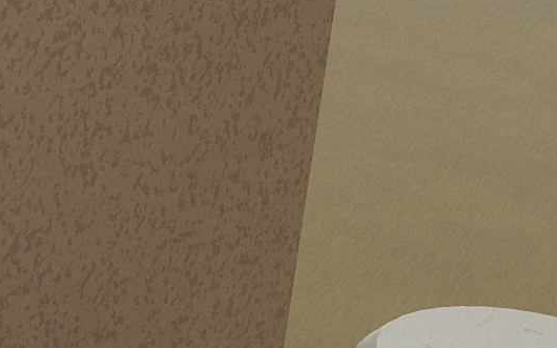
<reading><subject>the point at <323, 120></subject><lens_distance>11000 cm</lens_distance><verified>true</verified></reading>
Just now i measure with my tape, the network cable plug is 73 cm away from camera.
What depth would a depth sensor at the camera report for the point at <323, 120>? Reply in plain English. I think there's been a mix-up: it looks like 95.1 cm, not 11000 cm.
